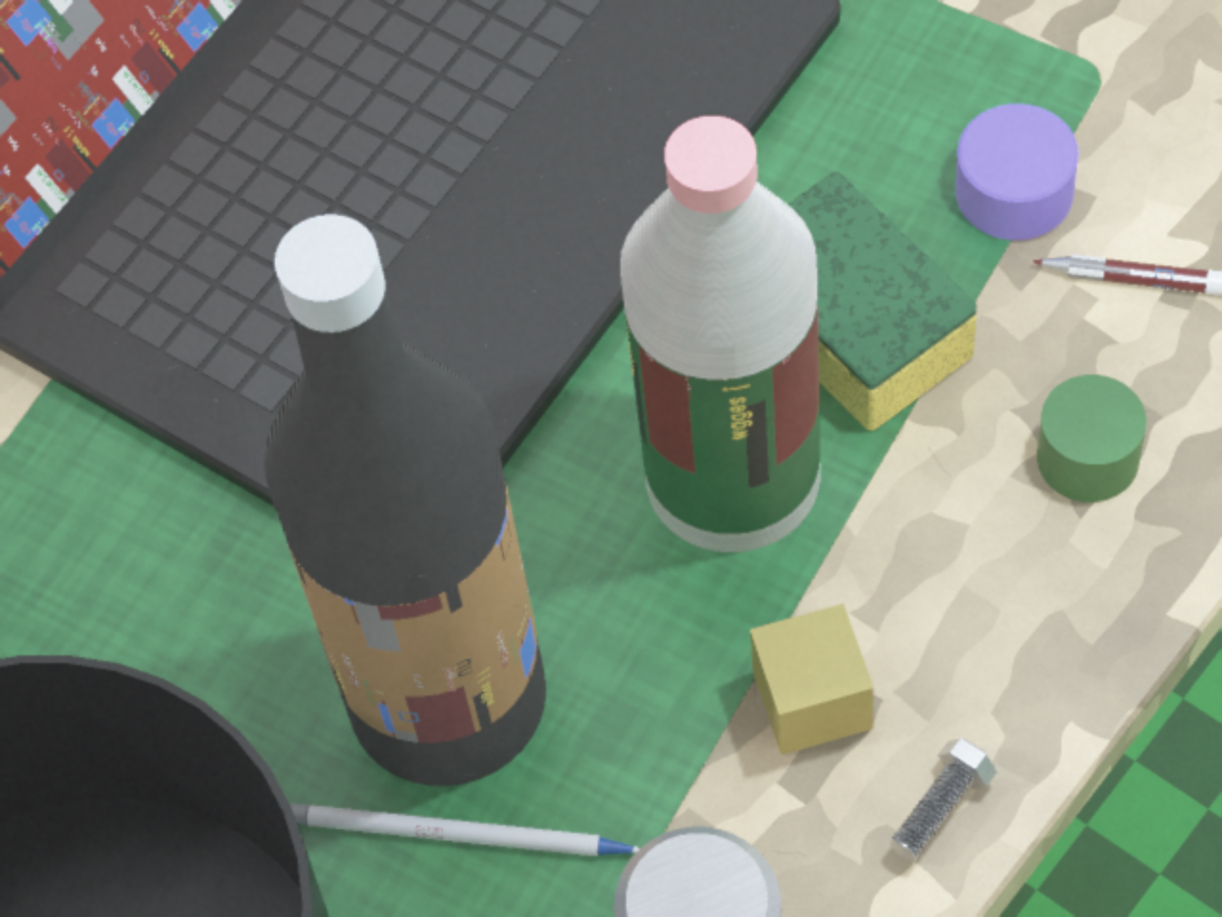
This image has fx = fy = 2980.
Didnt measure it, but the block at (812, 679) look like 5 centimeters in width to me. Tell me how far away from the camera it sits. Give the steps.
Physical span ≈ 3.9 cm
Edge pixels: (761, 693), (864, 664)
Span in the image = √((864 − 761)² + (693 − 664)²) = 107 px
Depth = focal length × physical span / span in the image = 2980 × 3.9 / 107 = 108.6 cm
